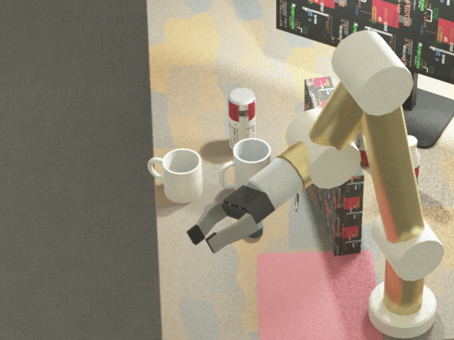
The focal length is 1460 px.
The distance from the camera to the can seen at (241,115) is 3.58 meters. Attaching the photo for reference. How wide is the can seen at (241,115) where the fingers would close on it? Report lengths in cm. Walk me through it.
Distance from the camera ≈ 358.0 cm (from the question)
Edge pixels: (228, 119), (255, 118)
Size in the image = √((255 − 228)² + (119 − 118)²) = 27 px
True size = distance from the camera × size in the image ÷ focal length = 358.0 × 27 ÷ 1460 = 6.6 cm
